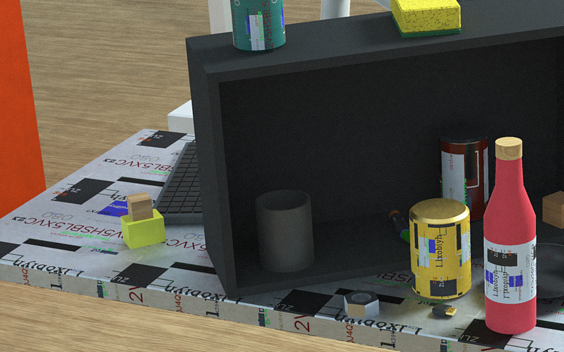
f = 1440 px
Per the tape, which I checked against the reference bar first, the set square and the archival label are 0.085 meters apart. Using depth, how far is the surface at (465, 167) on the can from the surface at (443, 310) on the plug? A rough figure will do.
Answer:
0.3 meters
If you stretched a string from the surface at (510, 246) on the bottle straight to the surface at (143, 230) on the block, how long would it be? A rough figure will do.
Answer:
0.6 meters
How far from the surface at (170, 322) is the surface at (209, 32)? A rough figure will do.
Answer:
2.3 meters
